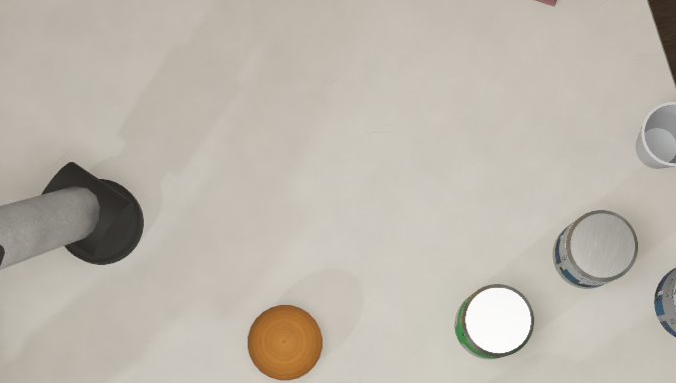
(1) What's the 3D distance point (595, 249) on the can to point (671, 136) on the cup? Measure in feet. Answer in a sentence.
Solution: That's roughly 0.7 ft.
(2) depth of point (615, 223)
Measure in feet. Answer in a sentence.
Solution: Point (615, 223) sits about 5.1 ft away.
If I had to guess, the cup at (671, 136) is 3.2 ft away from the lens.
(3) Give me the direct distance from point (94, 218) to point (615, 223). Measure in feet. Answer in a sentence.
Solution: It's about 1.7 ft.
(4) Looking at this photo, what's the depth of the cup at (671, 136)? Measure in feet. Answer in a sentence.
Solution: It's roughly 5.5 ft from the lens.
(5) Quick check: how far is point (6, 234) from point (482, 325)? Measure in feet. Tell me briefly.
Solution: Approximately 1.7 ft.
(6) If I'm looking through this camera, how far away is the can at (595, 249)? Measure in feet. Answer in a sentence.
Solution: It's about 5.1 ft away.
